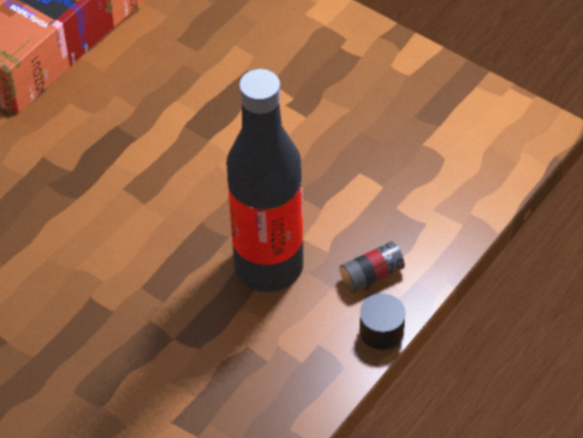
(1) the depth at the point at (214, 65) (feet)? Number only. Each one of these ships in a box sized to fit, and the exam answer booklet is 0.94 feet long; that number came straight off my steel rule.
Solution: 5.5
